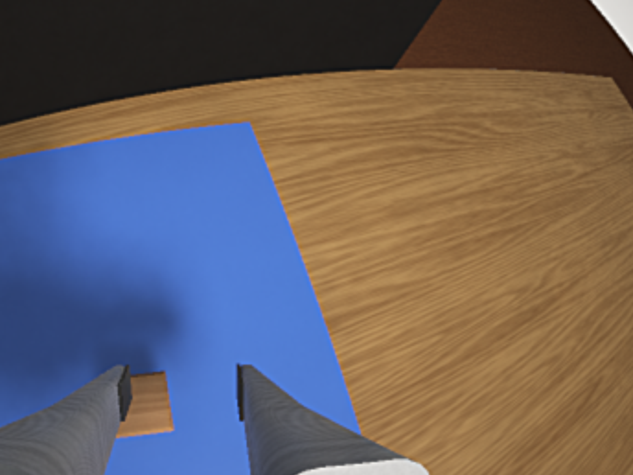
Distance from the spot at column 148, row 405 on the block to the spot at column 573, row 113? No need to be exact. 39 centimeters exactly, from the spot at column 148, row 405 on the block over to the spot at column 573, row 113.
39 centimeters

